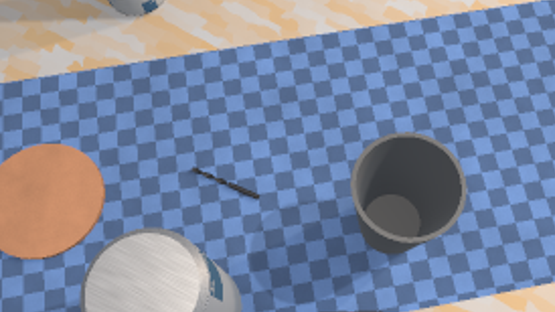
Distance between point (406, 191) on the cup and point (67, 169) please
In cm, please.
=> I'd say 26.3 cm.
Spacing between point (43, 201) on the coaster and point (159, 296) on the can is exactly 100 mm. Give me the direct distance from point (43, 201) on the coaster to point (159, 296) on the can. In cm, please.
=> It's 10 cm.
